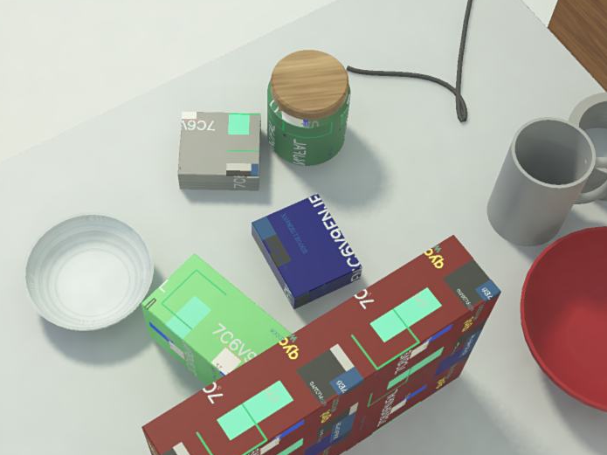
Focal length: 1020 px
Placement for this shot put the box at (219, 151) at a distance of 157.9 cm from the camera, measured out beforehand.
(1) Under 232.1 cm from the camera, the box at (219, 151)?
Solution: yes
